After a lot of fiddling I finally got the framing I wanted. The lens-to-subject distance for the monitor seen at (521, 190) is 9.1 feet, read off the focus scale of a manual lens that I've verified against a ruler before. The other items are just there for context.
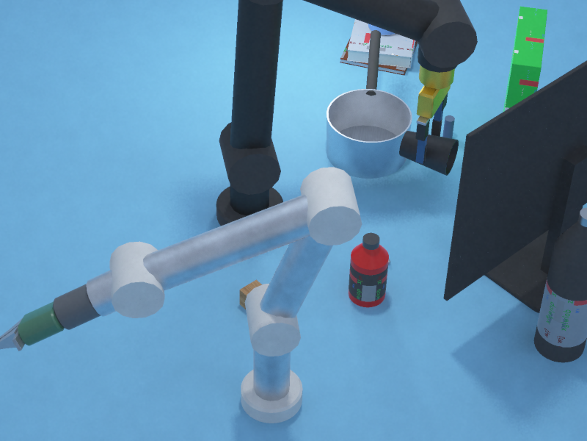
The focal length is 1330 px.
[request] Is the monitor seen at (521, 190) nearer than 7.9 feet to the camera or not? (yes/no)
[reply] No
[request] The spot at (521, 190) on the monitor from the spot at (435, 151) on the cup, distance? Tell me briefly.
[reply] 1.2 feet
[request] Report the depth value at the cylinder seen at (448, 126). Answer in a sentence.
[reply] That's 11.1 feet.
